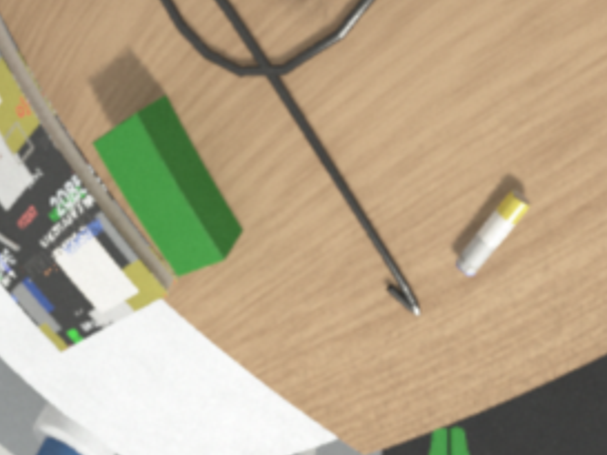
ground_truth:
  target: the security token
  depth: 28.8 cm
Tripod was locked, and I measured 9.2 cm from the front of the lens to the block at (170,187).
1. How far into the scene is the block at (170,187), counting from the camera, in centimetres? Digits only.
9.2
